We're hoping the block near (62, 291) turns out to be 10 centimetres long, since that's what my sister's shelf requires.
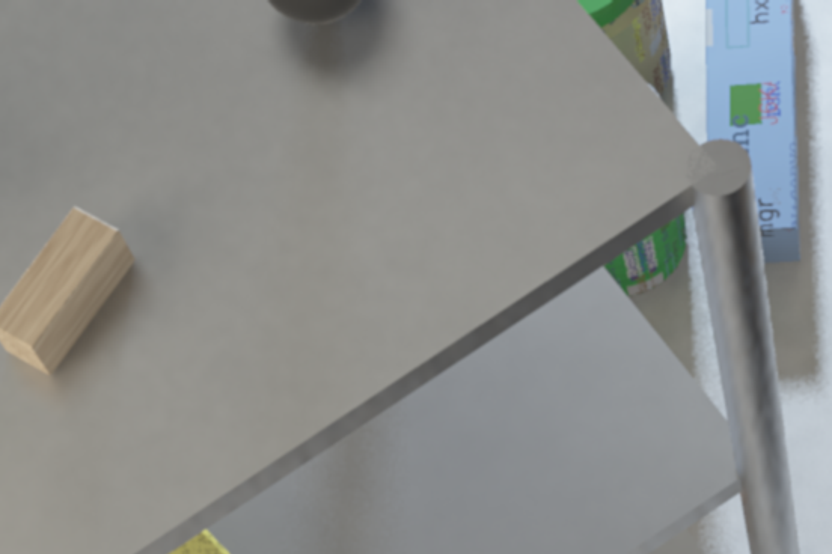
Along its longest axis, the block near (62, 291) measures 5.2 centimetres.
